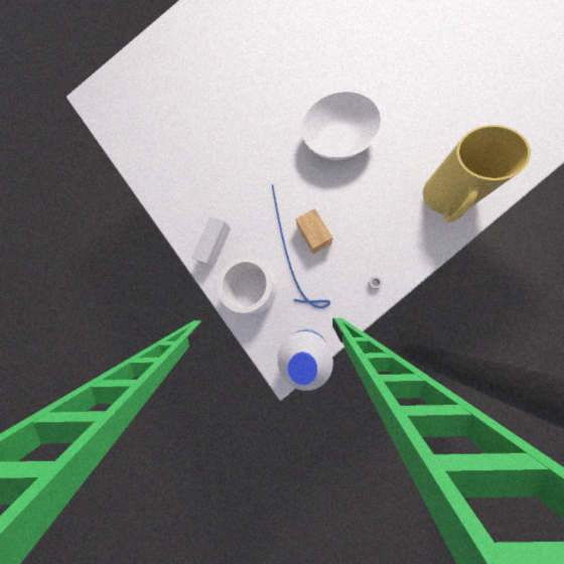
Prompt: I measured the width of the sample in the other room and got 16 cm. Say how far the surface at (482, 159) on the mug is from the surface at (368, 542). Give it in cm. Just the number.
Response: 130.5

